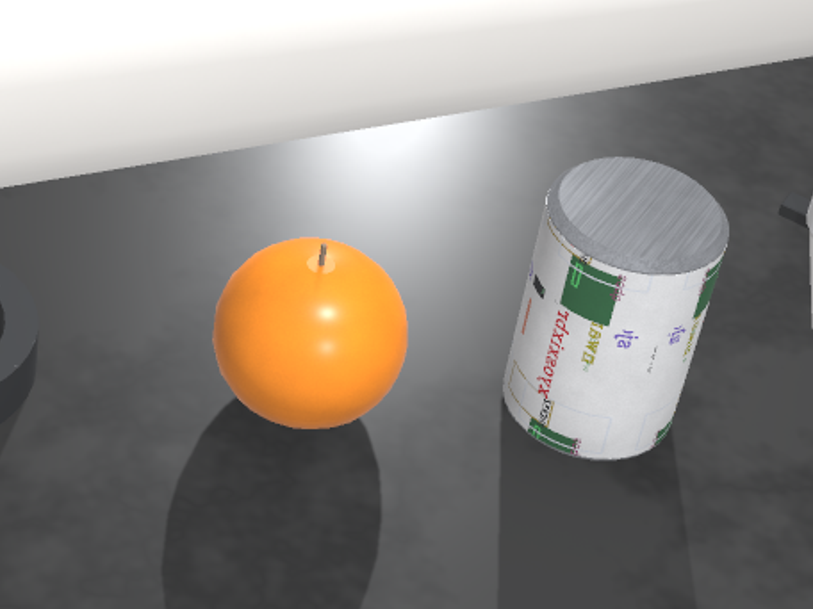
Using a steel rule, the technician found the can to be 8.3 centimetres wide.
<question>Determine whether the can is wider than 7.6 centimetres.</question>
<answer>yes</answer>
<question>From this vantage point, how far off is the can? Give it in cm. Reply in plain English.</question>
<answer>It's 97.3 centimetres away.</answer>
